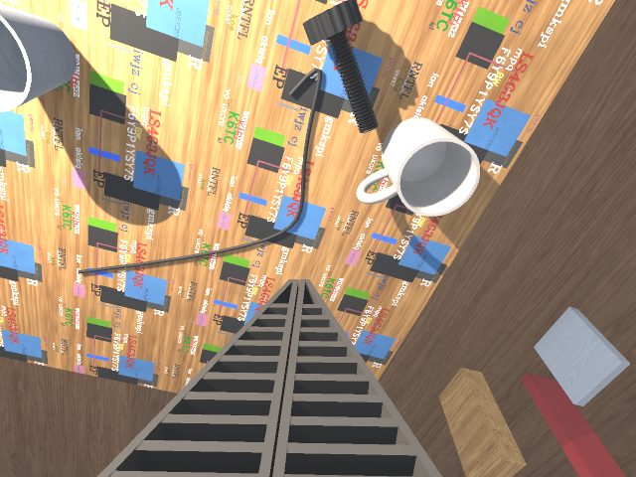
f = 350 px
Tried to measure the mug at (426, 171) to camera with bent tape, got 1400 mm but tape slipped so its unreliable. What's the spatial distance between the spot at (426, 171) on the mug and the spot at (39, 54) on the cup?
I'd say 363 mm.

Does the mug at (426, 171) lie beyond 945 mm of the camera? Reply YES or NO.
NO

